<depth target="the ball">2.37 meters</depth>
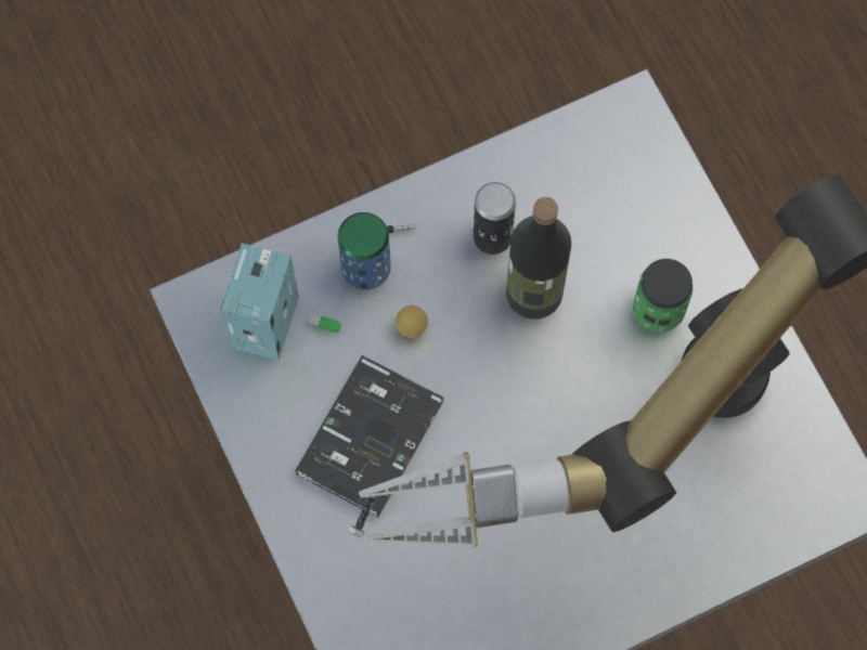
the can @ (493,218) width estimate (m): 0.05
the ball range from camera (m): 2.37
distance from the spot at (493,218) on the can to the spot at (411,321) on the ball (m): 0.16
